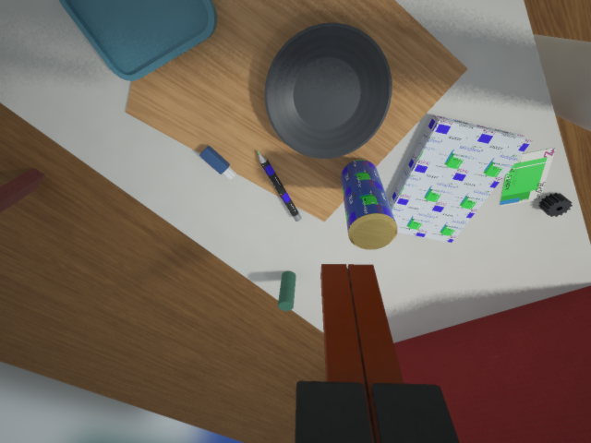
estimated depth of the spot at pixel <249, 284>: 179 cm
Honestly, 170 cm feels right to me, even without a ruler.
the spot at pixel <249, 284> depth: 179 cm
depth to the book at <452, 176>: 37 cm
